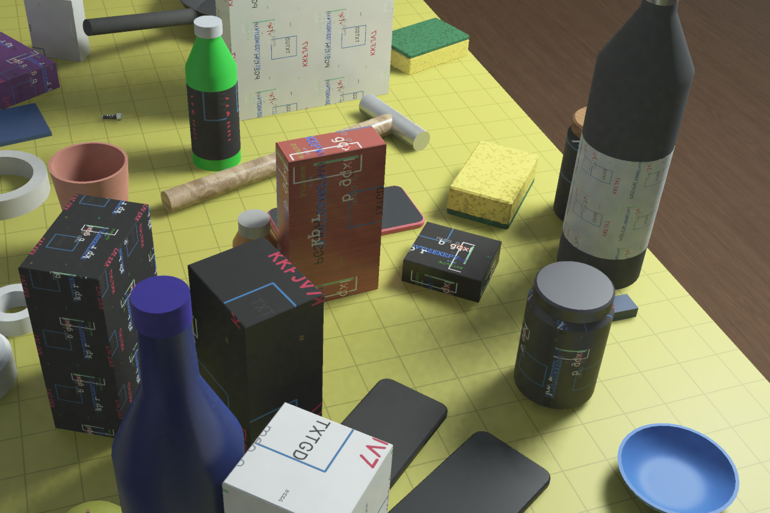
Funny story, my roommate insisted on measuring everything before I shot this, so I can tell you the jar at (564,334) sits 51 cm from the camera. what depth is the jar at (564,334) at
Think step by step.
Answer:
Distance ≈ 51.0 cm (from the question)
No estimate is needed, so the answer is 51.0 cm.
